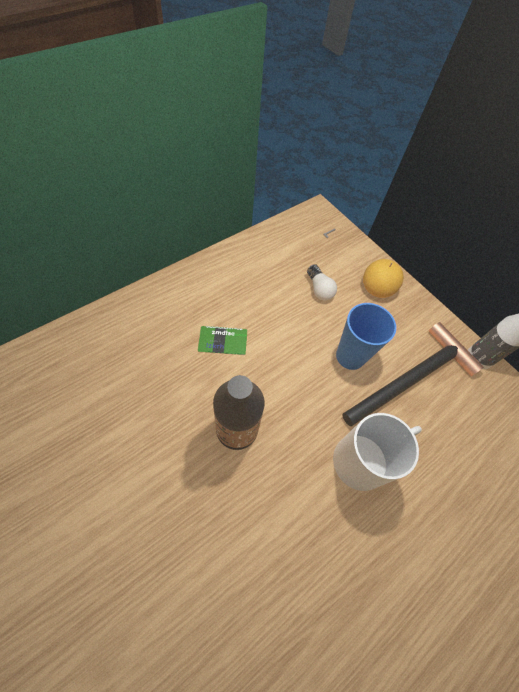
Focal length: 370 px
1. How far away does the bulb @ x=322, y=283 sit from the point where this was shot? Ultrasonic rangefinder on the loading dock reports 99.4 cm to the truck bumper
69.4 cm
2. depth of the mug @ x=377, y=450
58.8 cm
